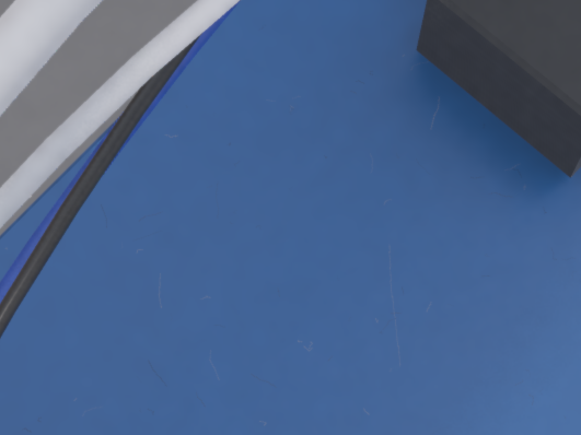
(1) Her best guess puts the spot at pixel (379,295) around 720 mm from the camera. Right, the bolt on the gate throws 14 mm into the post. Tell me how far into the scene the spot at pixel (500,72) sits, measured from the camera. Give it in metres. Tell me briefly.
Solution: It's 0.575 m away.
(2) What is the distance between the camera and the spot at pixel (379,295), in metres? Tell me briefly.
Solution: The depth is 0.58 m.
